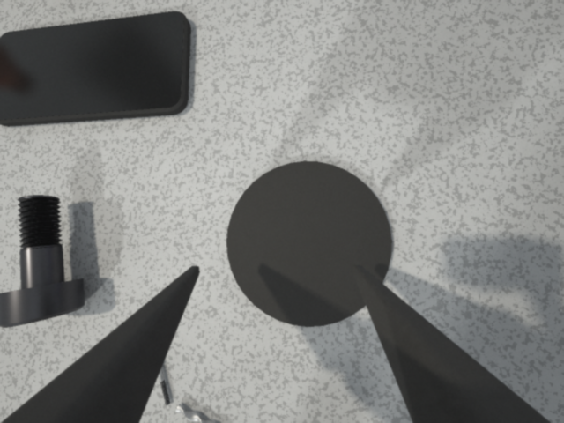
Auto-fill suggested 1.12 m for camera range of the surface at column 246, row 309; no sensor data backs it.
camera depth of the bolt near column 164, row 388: 0.15 m
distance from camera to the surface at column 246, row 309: 0.15 m
